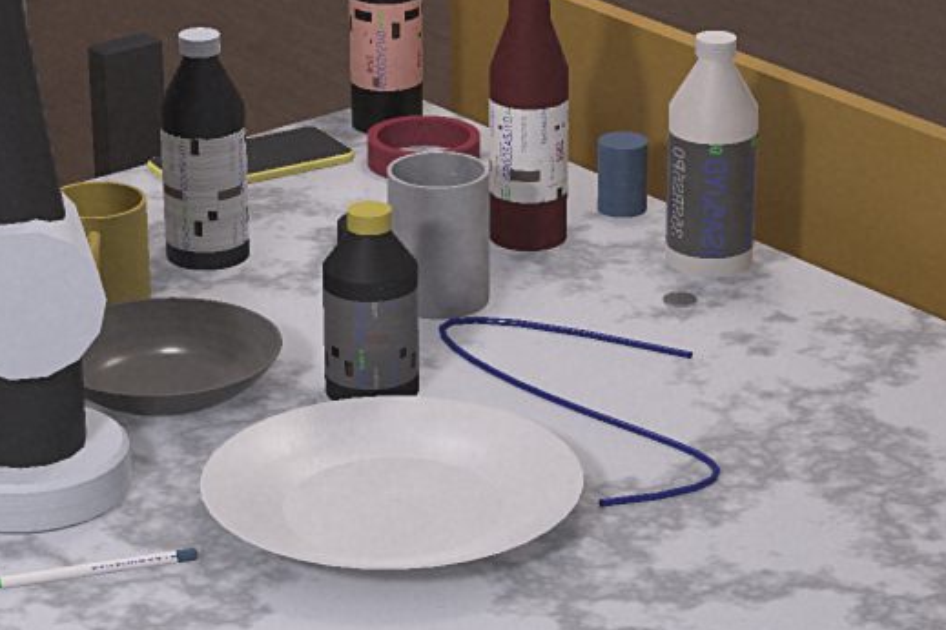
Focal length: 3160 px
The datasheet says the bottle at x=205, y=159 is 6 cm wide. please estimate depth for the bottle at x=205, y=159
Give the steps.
Real size = 6.0 cm (given)
Endpoints: (161, 151), (245, 147)
Apparent size = √((245 - 161)² + (151 - 147)²) = 84 px
Distance from the camera = focal length · real size / apparent size = 3160 · 6.0 / 84 = 225.7 cm
